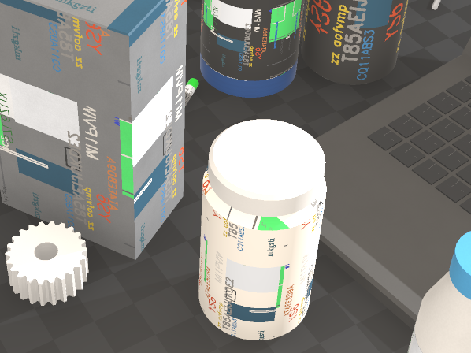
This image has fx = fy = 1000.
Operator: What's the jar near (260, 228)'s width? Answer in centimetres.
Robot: 5.9
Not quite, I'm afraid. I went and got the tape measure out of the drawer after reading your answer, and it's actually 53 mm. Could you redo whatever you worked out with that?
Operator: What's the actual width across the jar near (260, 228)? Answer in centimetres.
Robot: 5.3
